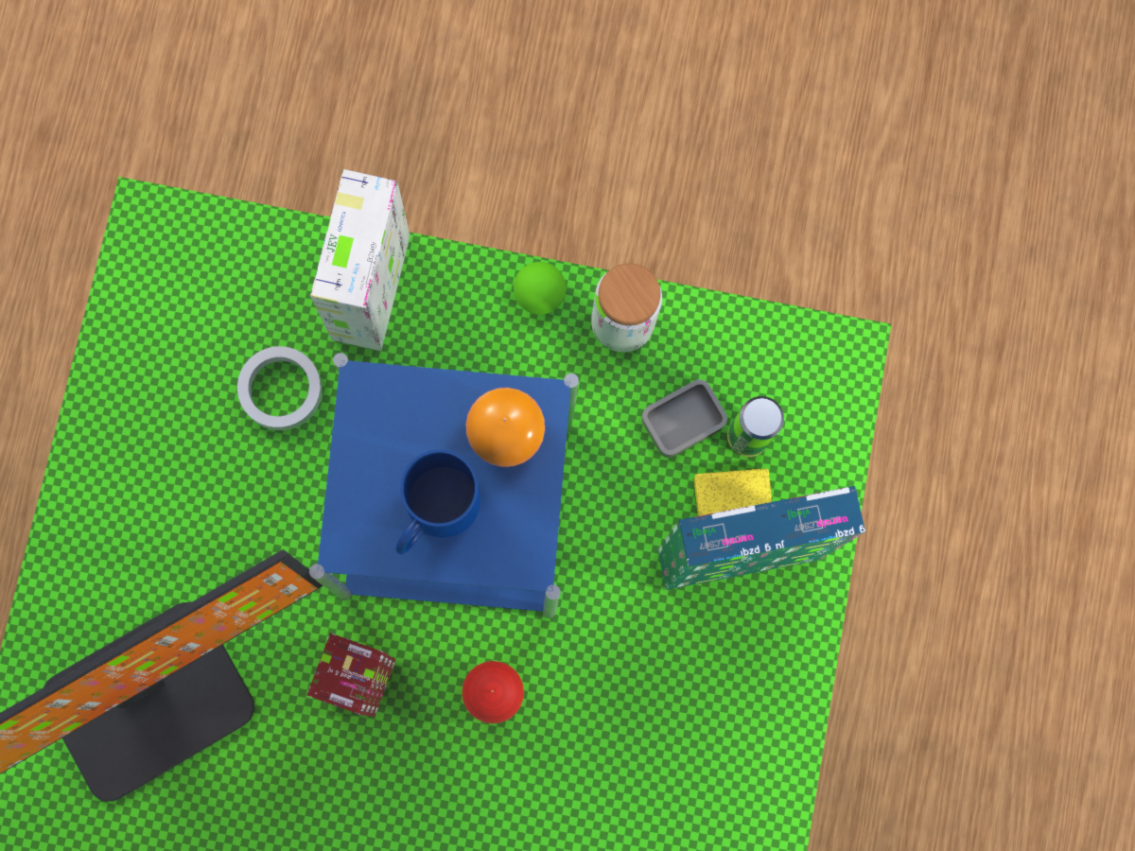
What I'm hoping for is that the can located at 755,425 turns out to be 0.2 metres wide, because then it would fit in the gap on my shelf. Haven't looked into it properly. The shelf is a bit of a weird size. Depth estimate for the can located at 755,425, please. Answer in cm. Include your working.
Actual size ≈ 5.1 cm
Endpoints: (738, 412), (772, 440)
Size in pixels = √((772 − 738)² + (440 − 412)²) = 44 px
Focal length ≈ 1720 px
Distance from the camera = focal length × actual size ÷ size in pixels = 1720 × 5.1 ÷ 44 = 199.4 cm
